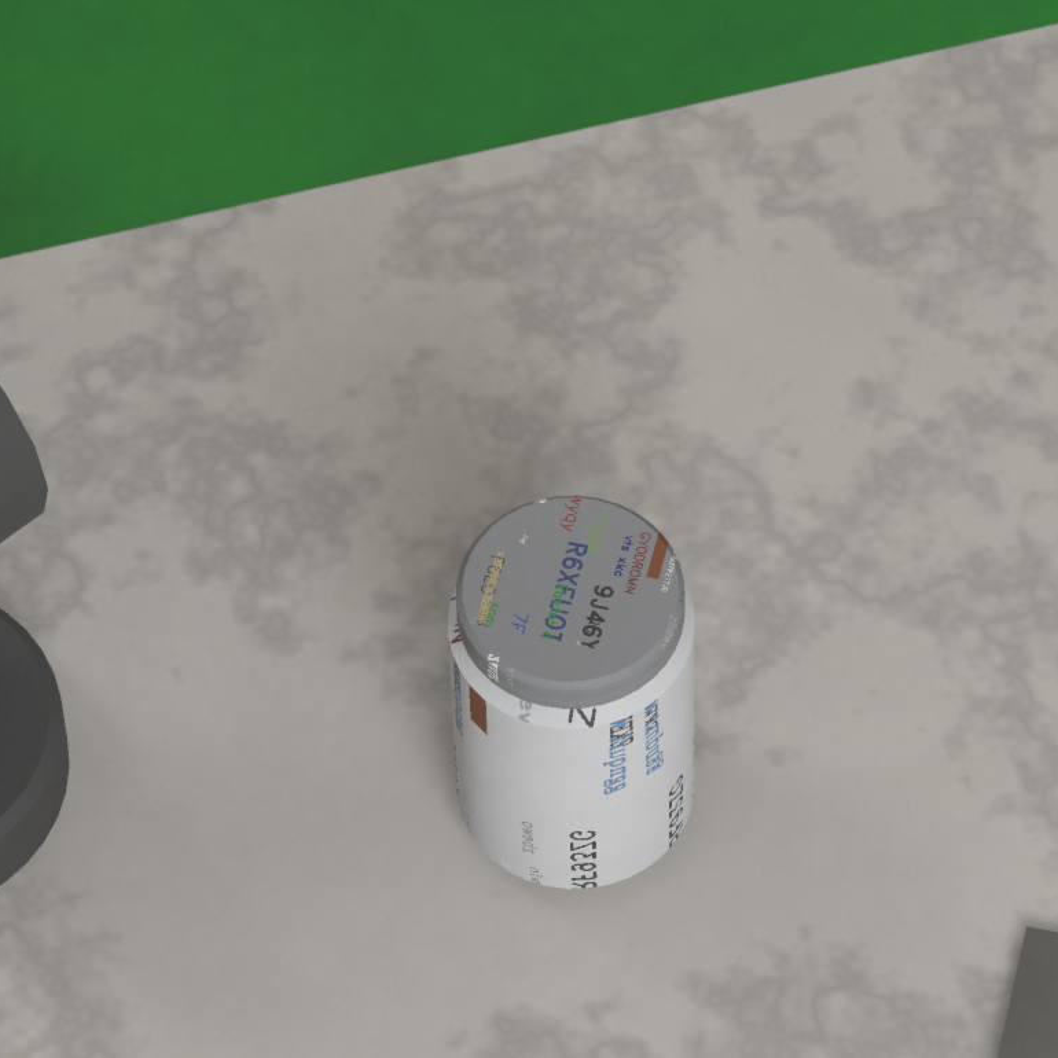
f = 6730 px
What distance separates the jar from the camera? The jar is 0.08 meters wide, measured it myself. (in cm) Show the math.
Real size = 8.0 cm (as stated)
Edge pixels: (451, 692), (694, 692)
Size in pixels = 694 - 451 = 243 px
Depth = focal length * real size / size in pixels = 6730 * 8.0 / 243 = 221.6 cm
